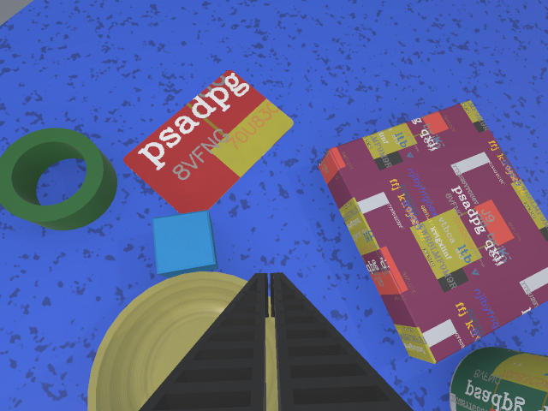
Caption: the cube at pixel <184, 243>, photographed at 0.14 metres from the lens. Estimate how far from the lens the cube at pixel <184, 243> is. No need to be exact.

0.14 metres

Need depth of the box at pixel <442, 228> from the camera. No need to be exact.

0.16 metres

